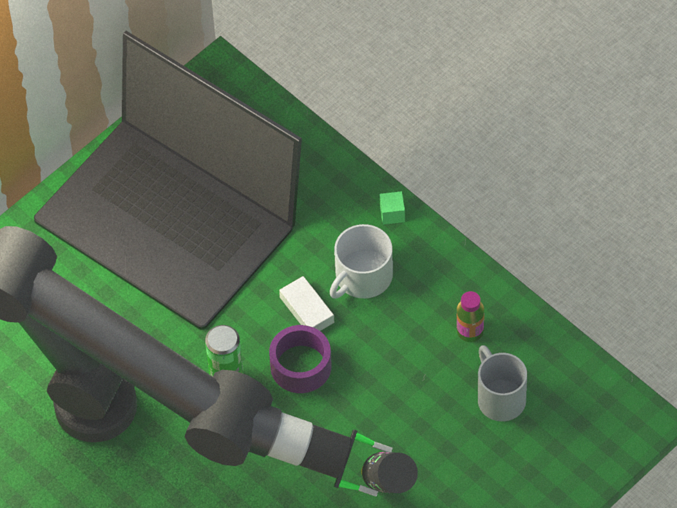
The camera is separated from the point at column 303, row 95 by 6.62 m.
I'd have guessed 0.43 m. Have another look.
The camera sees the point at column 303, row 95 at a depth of 6.62 m.
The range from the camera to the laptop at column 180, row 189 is 5.51 m.
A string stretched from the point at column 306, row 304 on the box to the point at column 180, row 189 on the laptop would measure 0.31 m.
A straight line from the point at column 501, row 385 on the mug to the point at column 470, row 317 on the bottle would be 0.12 m long.
